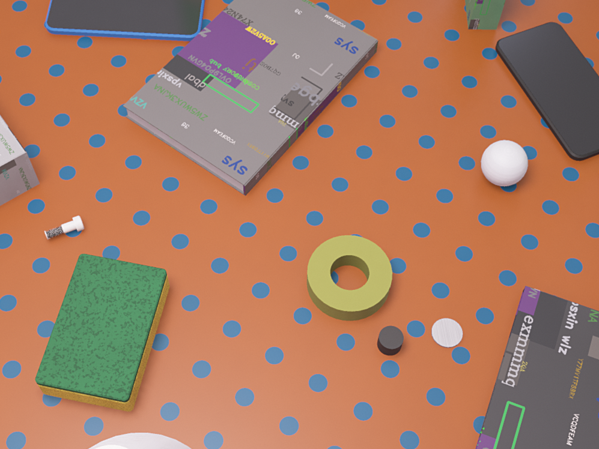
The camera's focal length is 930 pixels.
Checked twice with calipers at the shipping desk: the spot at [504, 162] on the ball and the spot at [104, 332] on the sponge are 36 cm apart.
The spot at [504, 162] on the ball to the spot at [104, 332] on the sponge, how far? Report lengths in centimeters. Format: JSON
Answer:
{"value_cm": 36}
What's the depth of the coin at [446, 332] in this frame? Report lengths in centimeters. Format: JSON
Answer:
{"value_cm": 74.9}
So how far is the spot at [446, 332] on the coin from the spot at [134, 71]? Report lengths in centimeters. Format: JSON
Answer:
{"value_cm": 38.1}
